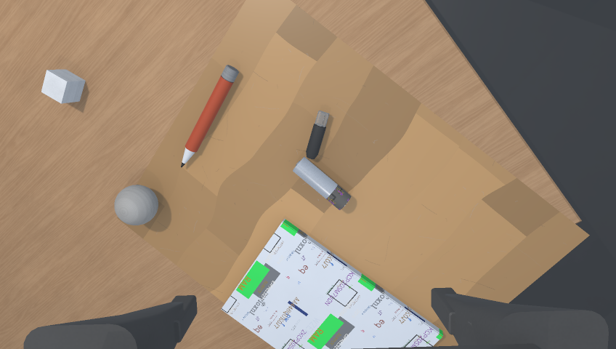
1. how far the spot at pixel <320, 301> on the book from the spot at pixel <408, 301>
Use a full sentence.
Between the spot at pixel <320, 301> on the book and the spot at pixel <408, 301>, the distance is 10.6 centimeters.
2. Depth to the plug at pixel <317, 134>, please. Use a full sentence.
The depth at the plug at pixel <317, 134> is 43.4 centimeters.
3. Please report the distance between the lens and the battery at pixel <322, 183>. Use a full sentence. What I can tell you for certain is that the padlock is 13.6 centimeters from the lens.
In camera coordinates, the battery at pixel <322, 183> has a depth of 44.1 centimeters.
